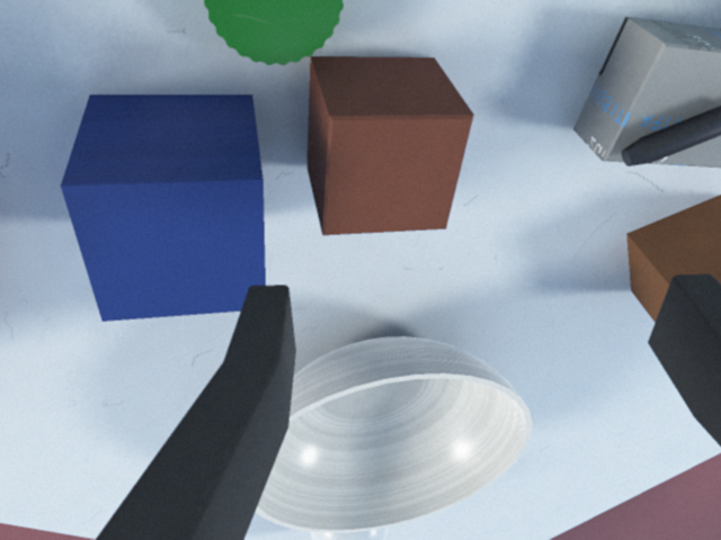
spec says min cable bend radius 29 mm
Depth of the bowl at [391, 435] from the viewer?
332 mm

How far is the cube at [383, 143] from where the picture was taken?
161 mm

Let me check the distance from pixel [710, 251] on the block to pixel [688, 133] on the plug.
77 mm

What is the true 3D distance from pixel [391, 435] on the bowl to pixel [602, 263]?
149 mm

